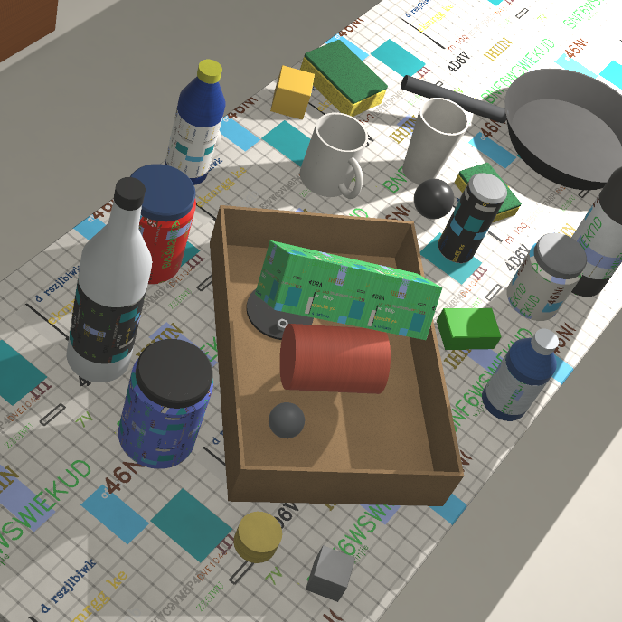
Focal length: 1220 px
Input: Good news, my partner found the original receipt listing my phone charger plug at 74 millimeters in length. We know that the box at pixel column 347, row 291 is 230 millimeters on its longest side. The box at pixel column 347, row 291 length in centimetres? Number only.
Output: 23
